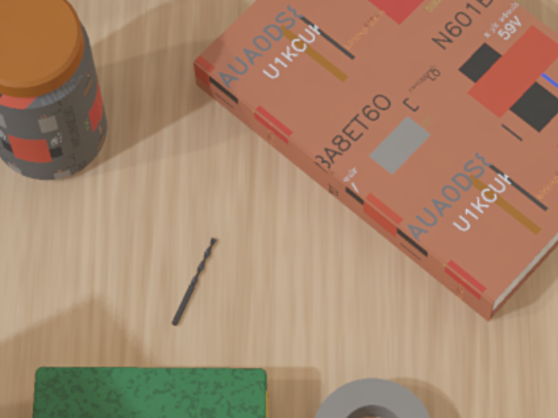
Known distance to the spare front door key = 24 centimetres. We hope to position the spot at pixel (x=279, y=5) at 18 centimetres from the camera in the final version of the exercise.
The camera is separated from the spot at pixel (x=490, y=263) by 101 centimetres.
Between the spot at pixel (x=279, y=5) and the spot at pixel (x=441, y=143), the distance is 12 centimetres.
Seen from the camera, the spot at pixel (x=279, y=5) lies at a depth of 107 centimetres.
